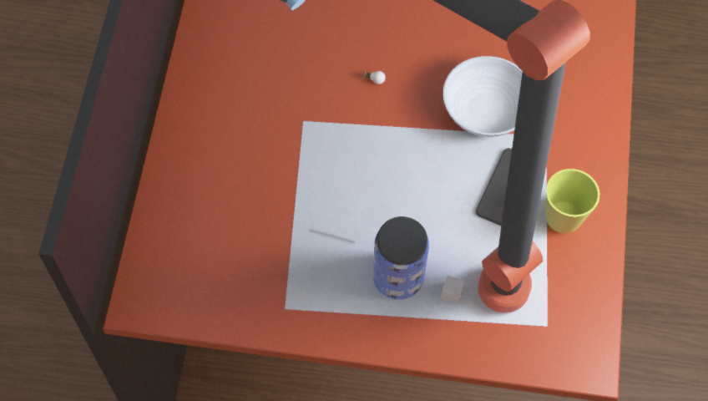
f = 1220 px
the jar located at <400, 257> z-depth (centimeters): 190
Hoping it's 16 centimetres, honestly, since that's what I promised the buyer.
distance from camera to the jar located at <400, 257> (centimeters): 190
